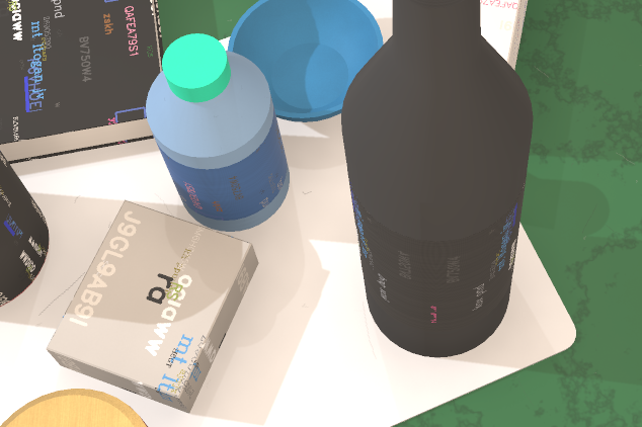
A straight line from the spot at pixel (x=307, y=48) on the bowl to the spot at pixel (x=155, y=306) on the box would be 7 inches long.
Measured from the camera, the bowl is 28 inches away.
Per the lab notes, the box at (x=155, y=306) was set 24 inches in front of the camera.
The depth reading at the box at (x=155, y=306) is 24 inches.
